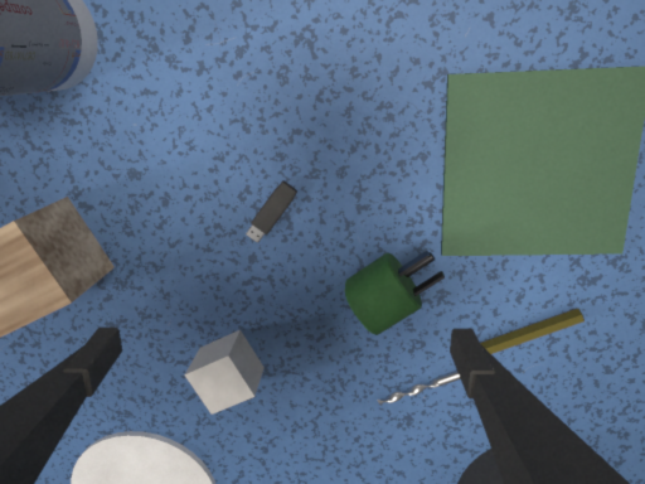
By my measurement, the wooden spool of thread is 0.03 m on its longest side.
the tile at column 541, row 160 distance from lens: 0.242 m
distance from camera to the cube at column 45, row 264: 0.235 m
